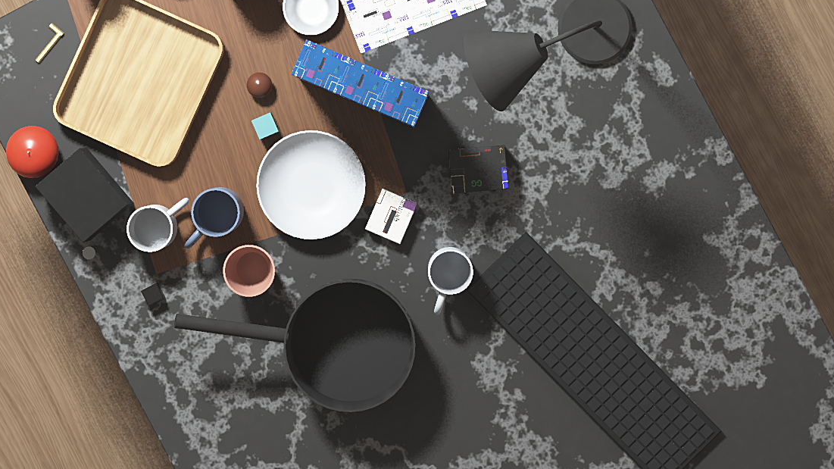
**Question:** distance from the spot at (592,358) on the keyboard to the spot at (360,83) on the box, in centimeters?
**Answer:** Approximately 61 cm.

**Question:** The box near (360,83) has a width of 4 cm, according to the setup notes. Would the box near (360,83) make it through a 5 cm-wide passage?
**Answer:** Yep

